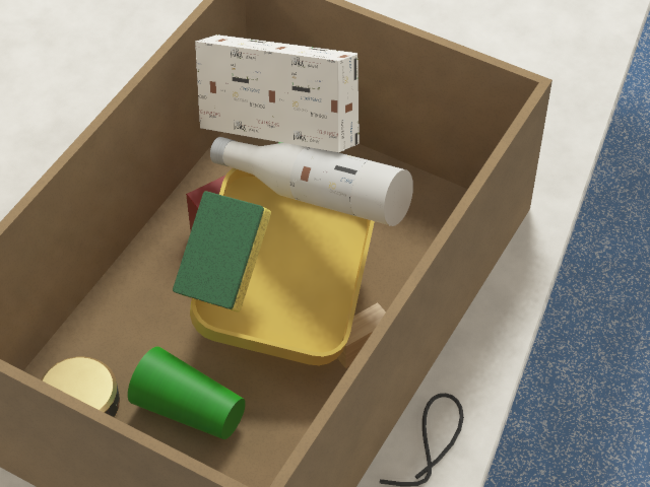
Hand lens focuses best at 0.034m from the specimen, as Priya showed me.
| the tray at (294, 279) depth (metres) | 1.58 |
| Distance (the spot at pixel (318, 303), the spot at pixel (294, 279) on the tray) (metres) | 0.04 |
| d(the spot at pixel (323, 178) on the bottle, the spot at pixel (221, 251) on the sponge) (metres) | 0.13 |
